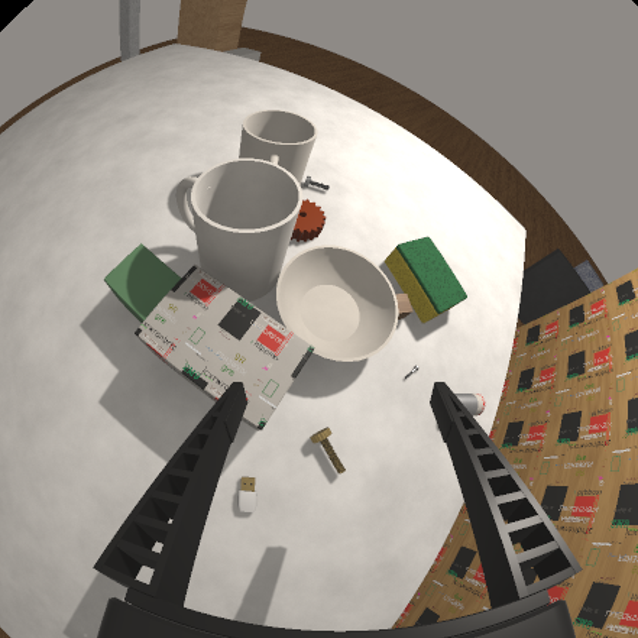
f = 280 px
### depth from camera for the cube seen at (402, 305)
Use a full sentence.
Measured from the camera, the cube seen at (402, 305) is 29.5 cm away.

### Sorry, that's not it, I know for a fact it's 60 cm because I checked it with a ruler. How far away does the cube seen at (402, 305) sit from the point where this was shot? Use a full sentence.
The cube seen at (402, 305) sits 60 cm from the camera.

